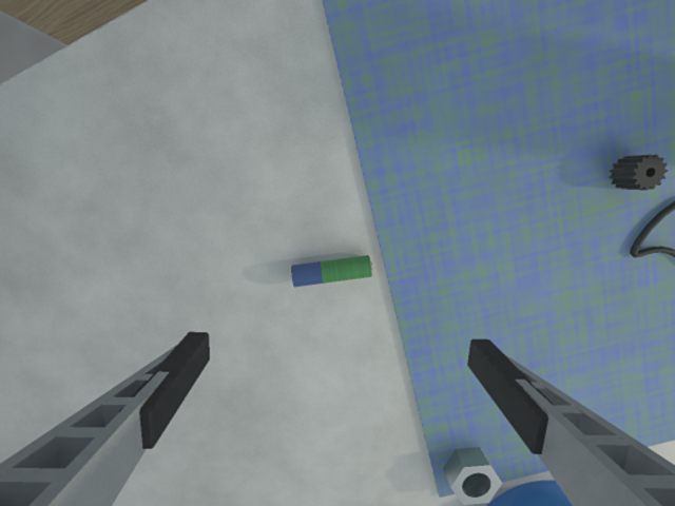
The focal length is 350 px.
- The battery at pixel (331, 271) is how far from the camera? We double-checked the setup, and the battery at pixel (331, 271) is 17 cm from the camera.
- 17 cm.
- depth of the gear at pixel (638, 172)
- 16 cm.
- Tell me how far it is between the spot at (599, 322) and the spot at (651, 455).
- 17.1 cm.
